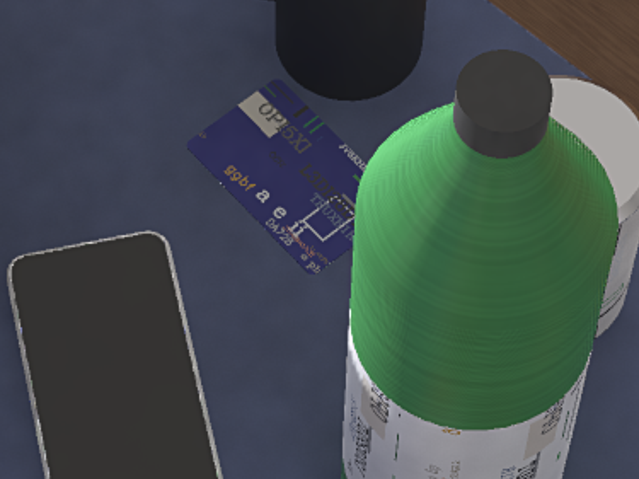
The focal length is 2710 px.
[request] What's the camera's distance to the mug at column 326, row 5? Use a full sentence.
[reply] The range from the camera to the mug at column 326, row 5 is 113.5 cm.
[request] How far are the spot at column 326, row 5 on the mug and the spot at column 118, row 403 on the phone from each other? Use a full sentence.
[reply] A straight line from the spot at column 326, row 5 on the mug to the spot at column 118, row 403 on the phone would be 18.7 cm long.
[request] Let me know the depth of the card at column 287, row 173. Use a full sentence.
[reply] Measured from the camera, the card at column 287, row 173 is 118 cm away.
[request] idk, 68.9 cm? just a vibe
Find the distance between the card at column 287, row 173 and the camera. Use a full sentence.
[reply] The card at column 287, row 173 has a depth from the camera of 118 cm.
